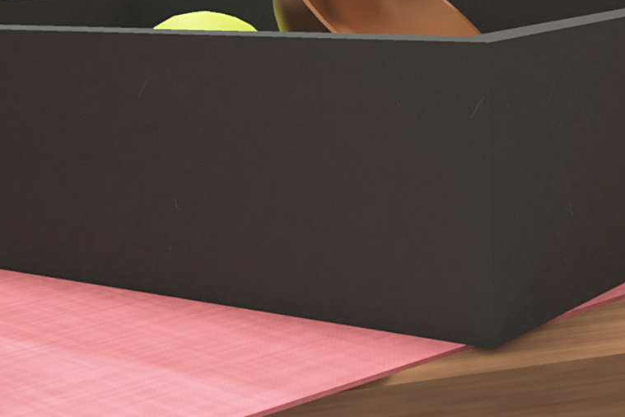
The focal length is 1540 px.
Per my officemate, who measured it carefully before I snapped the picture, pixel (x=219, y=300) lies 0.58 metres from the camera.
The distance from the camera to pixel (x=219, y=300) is 0.58 metres.
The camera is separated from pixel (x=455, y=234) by 0.51 metres.
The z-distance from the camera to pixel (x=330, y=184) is 0.54 metres.
